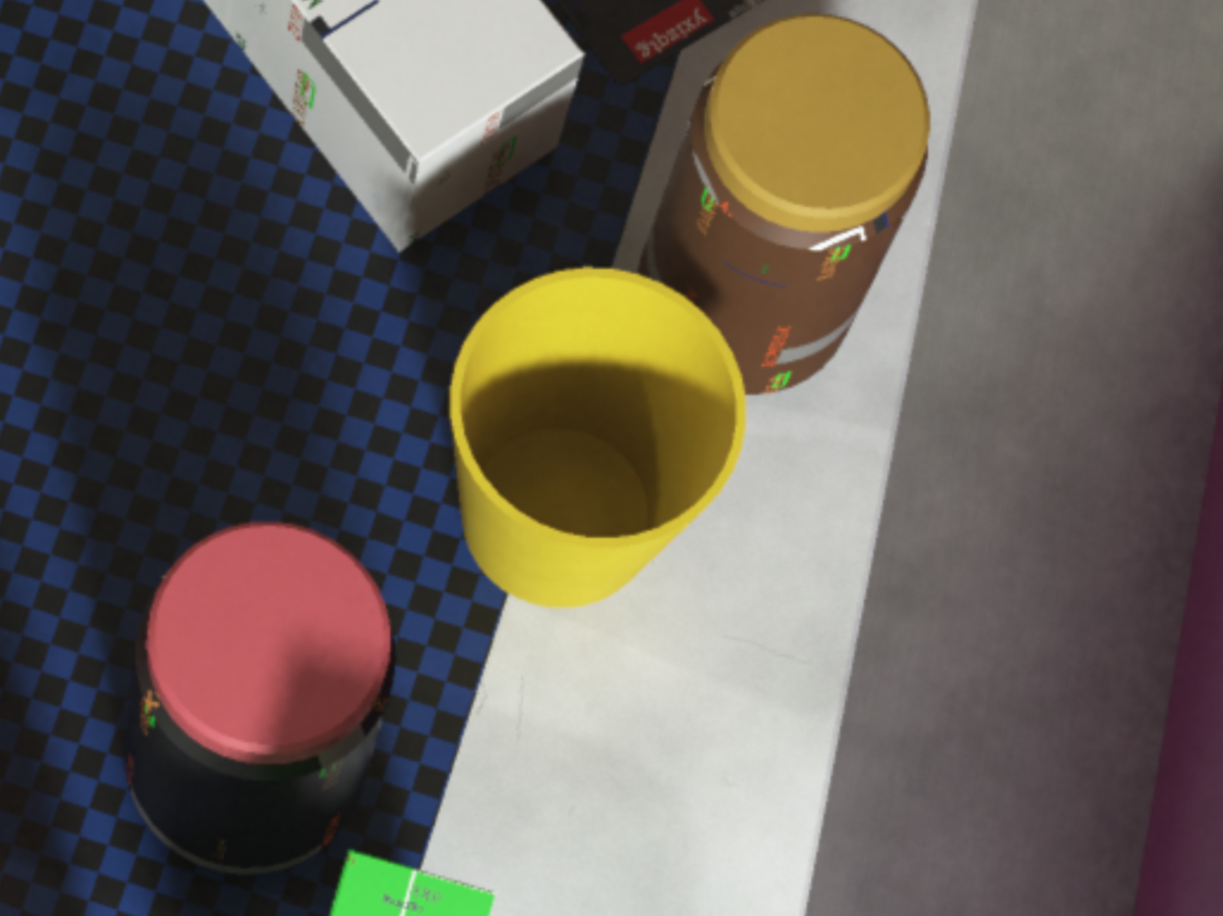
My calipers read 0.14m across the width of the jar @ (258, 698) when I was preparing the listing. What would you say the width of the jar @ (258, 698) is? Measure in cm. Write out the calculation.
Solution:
Actual size ≈ 14.0 cm, as given
Answer: 14.0 cm
